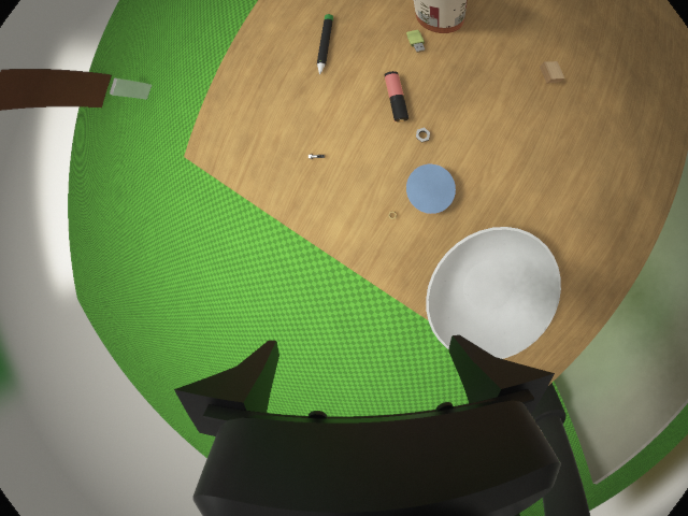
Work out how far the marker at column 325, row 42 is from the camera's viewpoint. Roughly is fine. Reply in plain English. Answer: About 27 centimetres.
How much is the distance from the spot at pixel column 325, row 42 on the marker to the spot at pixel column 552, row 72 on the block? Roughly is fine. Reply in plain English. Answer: roughly 30 centimetres
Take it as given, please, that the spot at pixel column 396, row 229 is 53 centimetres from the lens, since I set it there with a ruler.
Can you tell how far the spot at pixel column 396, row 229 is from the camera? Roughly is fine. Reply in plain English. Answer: According to the information above, 53 centimetres.
